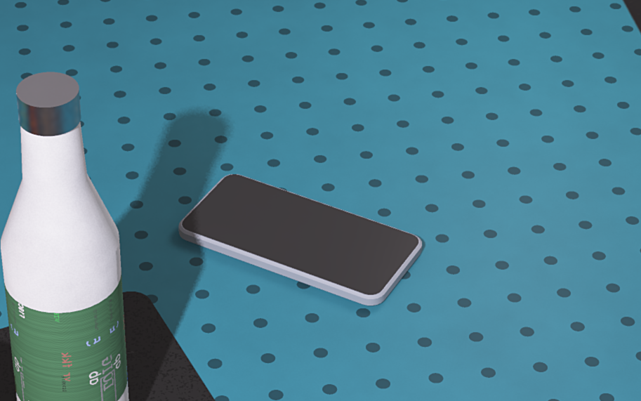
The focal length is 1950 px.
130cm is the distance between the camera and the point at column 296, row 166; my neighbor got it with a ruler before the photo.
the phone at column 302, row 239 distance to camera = 122.7cm
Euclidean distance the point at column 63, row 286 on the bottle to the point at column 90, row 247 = 2.4cm
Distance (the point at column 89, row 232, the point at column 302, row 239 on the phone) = 26cm
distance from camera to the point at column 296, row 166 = 130cm
